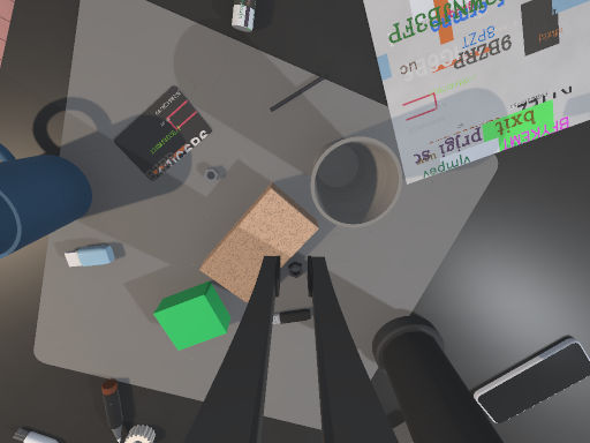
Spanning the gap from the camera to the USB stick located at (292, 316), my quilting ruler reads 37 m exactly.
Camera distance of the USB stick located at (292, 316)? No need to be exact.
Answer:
About 37 cm, going by the photo. Is 37 m a typo?
